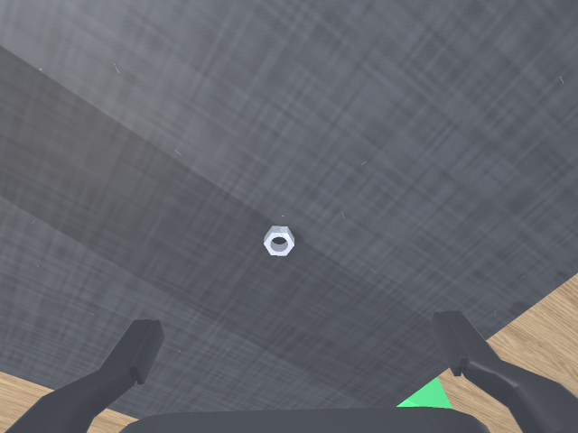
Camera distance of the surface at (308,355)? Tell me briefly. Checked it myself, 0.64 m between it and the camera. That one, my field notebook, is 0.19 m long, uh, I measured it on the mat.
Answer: Along the camera's viewing axis, the surface at (308,355) is 0.64 m out.
